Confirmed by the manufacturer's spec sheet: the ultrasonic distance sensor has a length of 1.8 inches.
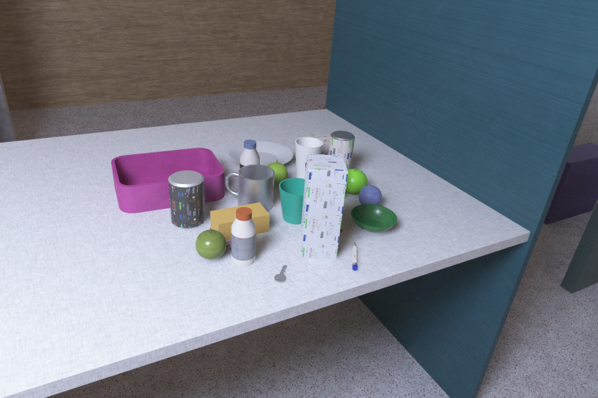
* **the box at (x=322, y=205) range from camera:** 34.8 inches
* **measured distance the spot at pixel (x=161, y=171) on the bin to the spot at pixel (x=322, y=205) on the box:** 20.7 inches
